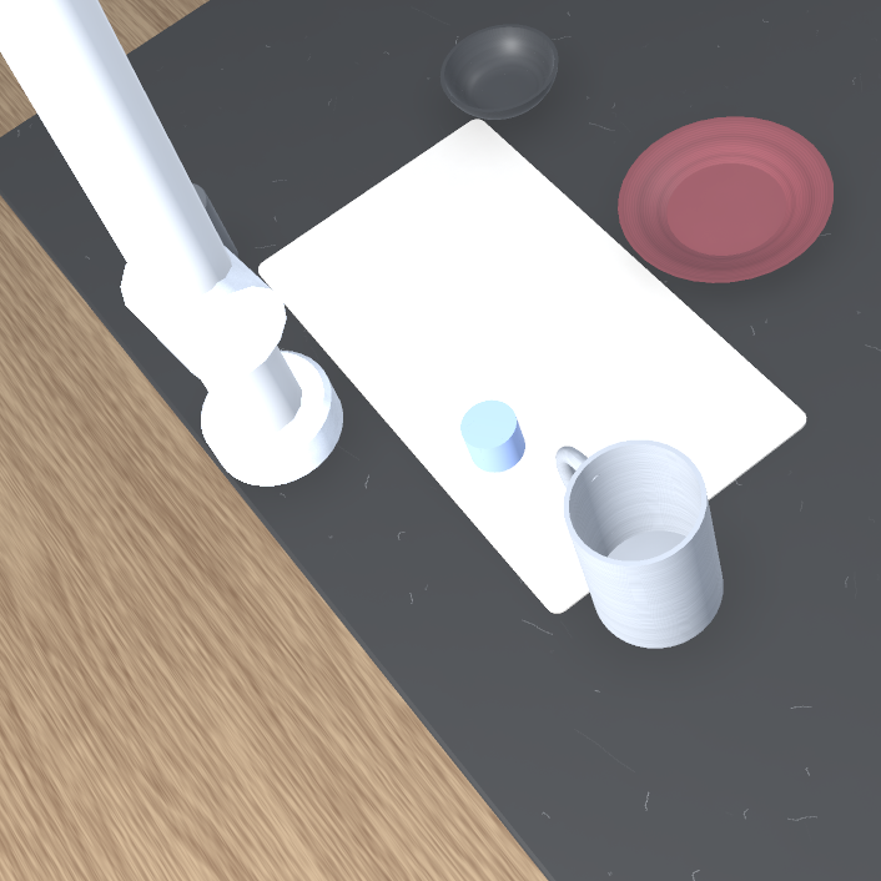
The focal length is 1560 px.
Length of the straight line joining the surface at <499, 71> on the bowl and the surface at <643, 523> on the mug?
41.7 centimeters
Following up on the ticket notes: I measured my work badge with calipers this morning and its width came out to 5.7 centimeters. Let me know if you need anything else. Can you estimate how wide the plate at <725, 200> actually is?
14.5 centimeters
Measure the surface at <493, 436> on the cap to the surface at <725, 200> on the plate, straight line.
24.6 centimeters
